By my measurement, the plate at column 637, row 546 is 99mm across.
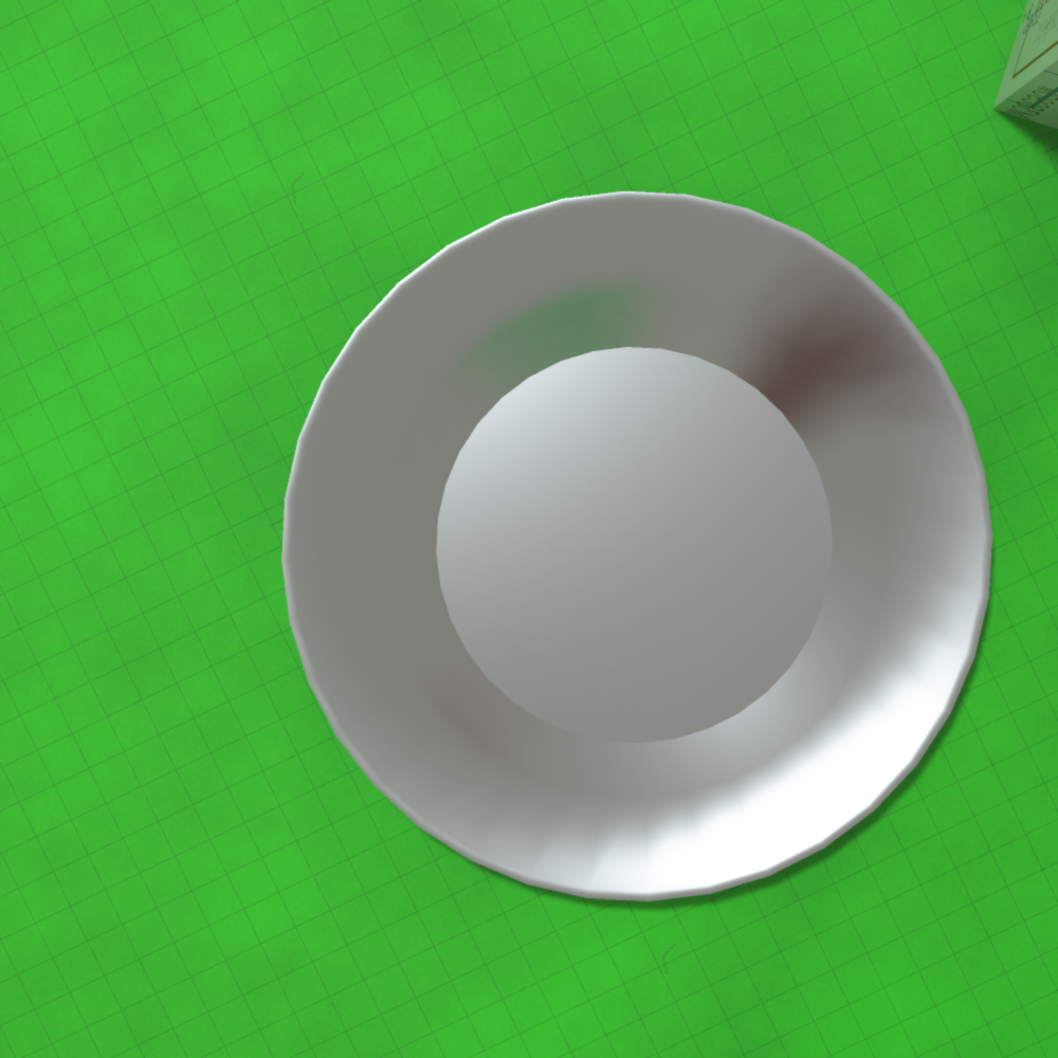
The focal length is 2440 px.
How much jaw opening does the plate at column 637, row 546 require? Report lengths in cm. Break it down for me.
Actual size ≈ 9.9 cm (as stated)
There's nothing to calculate: the width is 9.9 cm.
